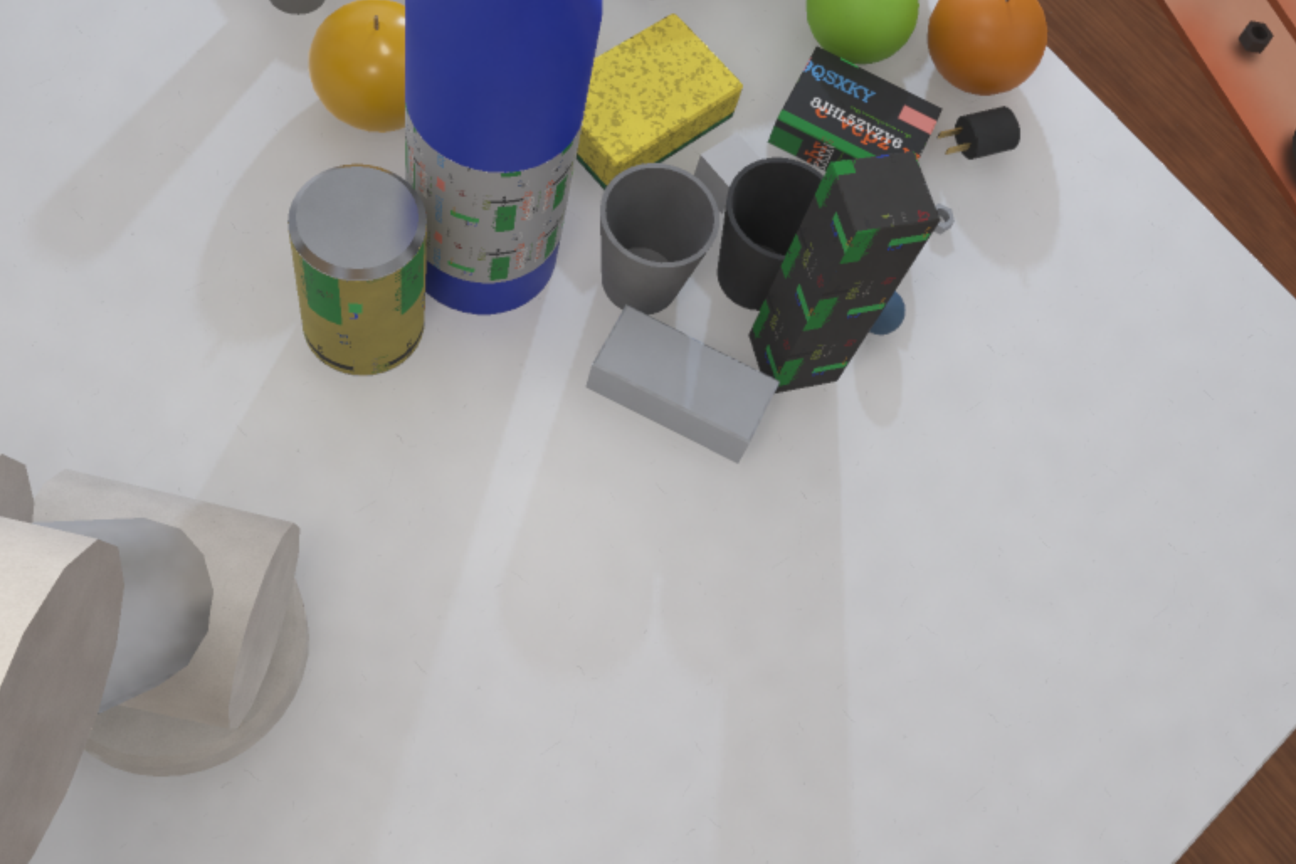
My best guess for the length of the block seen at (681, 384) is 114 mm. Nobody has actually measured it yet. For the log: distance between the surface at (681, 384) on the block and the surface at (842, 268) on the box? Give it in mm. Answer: 138 mm
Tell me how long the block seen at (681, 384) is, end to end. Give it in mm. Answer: 96 mm
